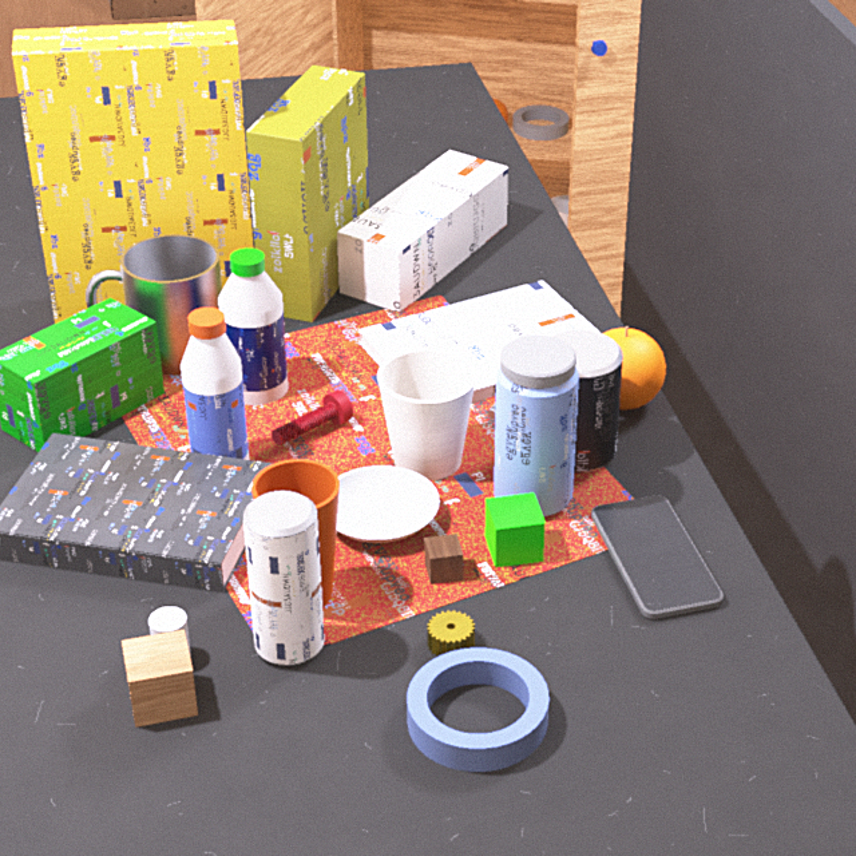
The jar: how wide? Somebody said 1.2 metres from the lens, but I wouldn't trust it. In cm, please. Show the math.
Distance from the camera ≈ 141.5 cm
Opposite edges: (495, 424), (575, 426)
Span in the image = √((575 - 495)² + (426 - 424)²) = 80 px
Focal length ≈ 1700 px
Actual span = distance from the camera · span in the image / focal length = 141.5 · 80 / 1700 = 6.7 cm
